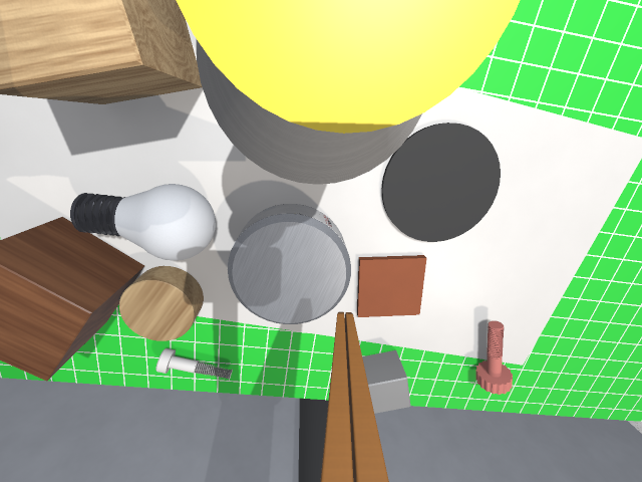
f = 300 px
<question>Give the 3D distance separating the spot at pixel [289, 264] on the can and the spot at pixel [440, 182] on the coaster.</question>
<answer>12.4 centimetres</answer>
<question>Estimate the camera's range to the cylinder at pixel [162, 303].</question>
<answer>22 centimetres</answer>
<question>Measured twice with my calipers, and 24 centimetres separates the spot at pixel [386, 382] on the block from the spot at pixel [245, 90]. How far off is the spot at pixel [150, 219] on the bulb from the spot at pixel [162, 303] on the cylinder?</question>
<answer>7 centimetres</answer>
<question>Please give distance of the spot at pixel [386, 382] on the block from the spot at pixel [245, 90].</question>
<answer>24 centimetres</answer>
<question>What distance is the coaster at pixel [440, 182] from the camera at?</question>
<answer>20 centimetres</answer>
